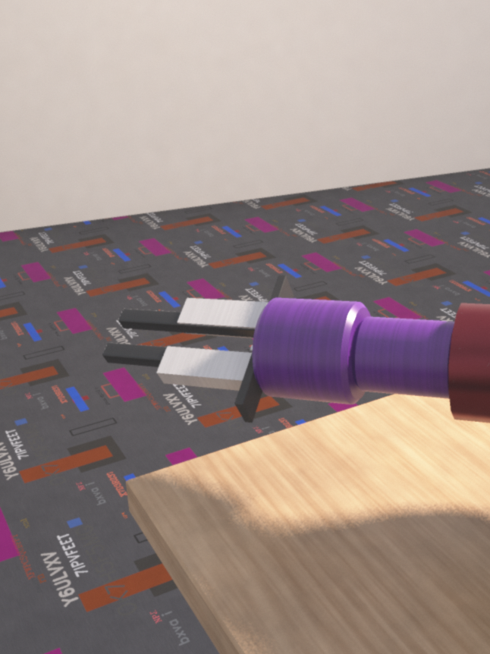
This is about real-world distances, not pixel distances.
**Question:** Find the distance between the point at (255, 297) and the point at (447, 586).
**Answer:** about 1997 mm

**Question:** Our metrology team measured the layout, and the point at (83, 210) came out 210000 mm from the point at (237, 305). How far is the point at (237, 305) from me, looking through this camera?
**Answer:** about 607 mm

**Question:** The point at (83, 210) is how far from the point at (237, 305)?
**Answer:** It looks closer to 2586 mm, so I'd double-check that 210000 mm.

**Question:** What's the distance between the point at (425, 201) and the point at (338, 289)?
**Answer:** about 850 mm

